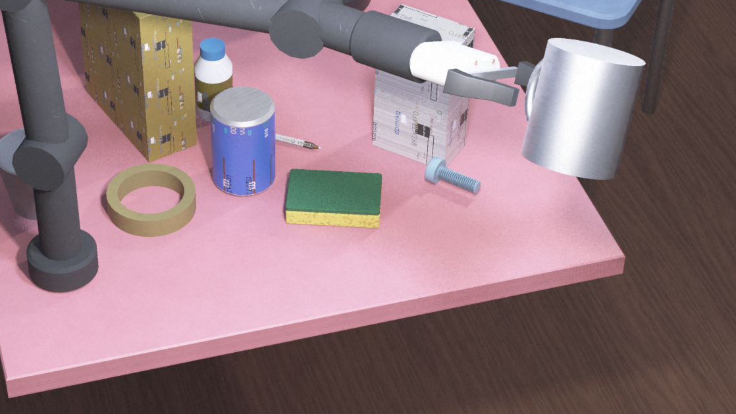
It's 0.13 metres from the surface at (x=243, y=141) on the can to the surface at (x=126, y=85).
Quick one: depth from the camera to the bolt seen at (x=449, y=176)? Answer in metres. The depth is 1.58 metres.
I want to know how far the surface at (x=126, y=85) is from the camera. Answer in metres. Depth: 1.59 metres.
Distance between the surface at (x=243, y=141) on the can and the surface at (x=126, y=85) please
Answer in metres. Straight line: 0.13 metres.
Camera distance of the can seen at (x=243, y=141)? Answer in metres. The depth is 1.53 metres.
